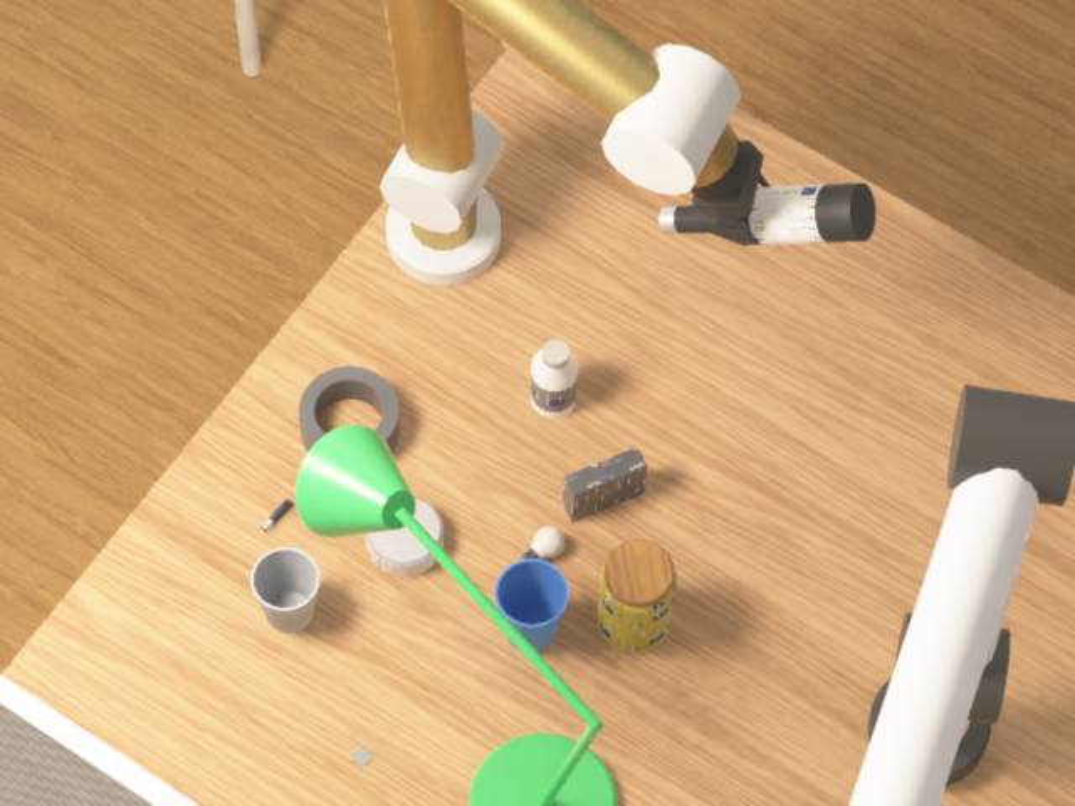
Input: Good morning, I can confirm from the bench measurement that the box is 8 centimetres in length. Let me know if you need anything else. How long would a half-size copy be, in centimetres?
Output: 4 centimetres
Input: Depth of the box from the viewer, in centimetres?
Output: around 275 centimetres
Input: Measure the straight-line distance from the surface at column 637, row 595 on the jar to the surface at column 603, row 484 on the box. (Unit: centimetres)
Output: around 14 centimetres
